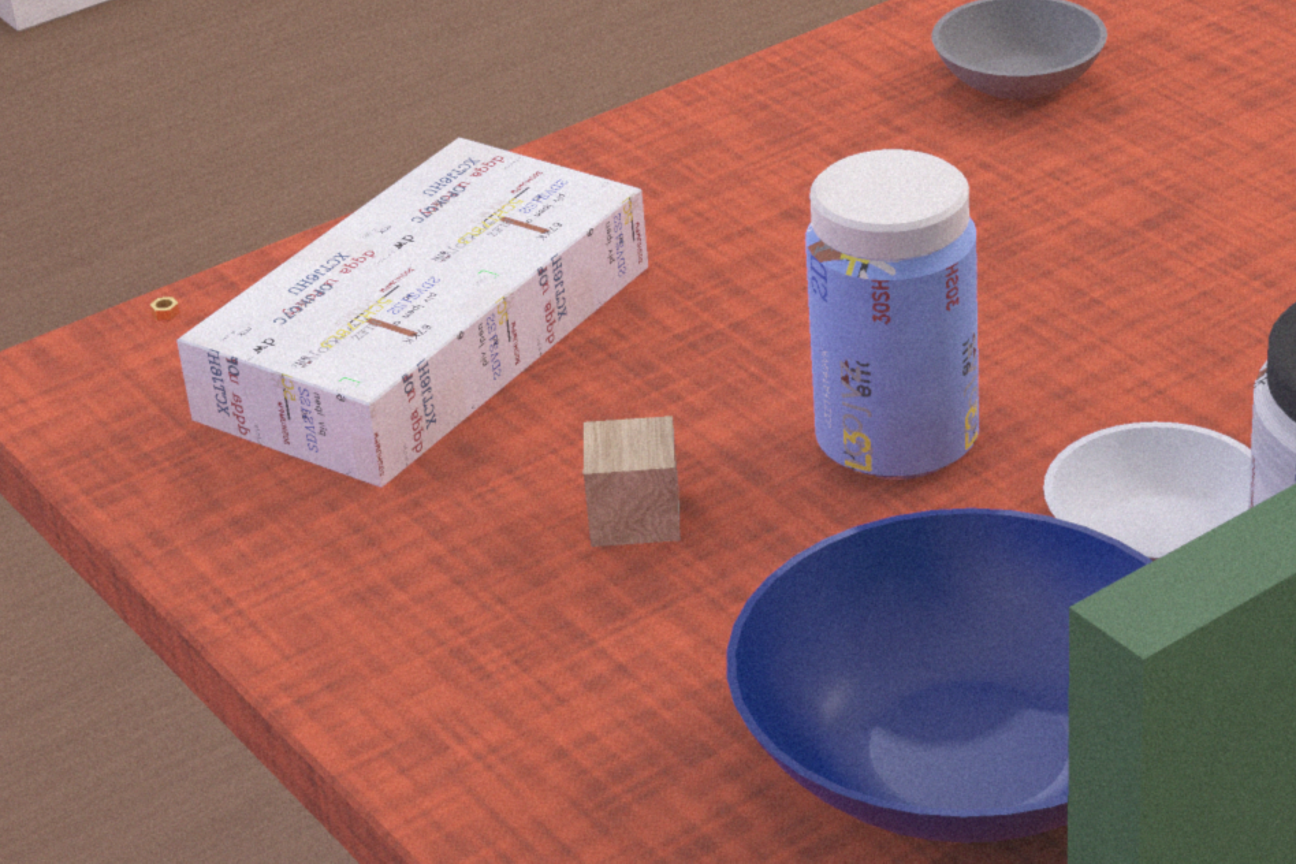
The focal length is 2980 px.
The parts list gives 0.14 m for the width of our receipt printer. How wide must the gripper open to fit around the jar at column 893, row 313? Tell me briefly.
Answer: Probably around 0.059 m.
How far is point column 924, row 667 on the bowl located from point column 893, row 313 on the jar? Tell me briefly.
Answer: Somewhere around 0.129 m.
